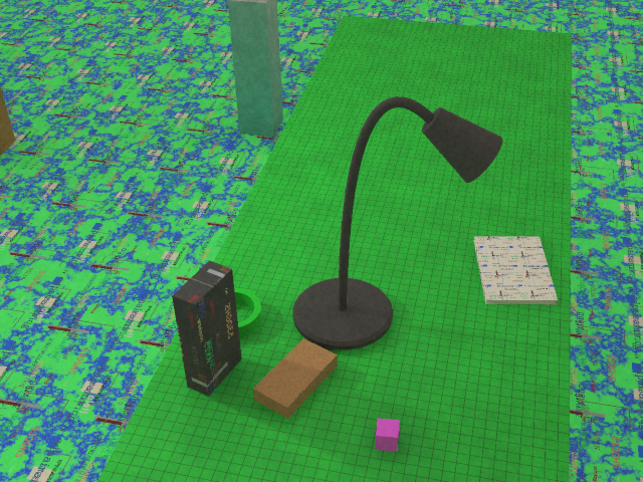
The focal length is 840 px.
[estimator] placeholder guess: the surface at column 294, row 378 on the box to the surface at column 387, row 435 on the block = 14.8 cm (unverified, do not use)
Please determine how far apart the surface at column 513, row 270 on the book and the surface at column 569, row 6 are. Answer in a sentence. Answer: In the real scene, the surface at column 513, row 270 on the book and the surface at column 569, row 6 are separated by 357.3 cm, point to point.
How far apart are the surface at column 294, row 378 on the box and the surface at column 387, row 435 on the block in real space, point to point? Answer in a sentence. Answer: The 3D distance between the surface at column 294, row 378 on the box and the surface at column 387, row 435 on the block comes to 16.9 cm.
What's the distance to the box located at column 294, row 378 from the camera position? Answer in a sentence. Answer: Seen from the camera, the box located at column 294, row 378 lies at a depth of 122.4 cm.
